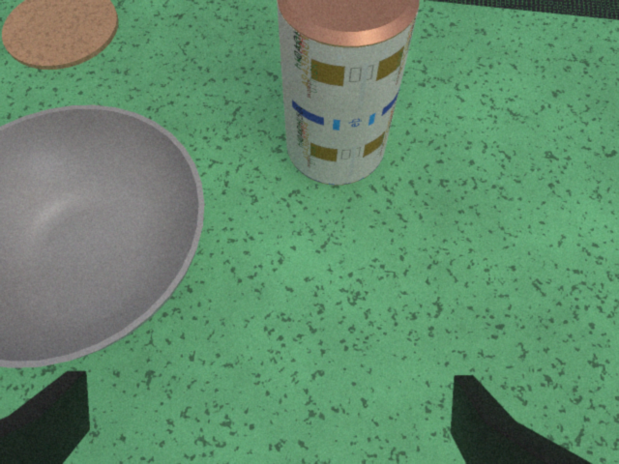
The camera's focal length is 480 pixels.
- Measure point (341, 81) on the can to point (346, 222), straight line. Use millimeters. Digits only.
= 100
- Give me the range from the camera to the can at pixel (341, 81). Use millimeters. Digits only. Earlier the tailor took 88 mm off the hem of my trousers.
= 228
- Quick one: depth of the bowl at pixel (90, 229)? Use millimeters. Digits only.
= 297
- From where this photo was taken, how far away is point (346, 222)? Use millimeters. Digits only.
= 304
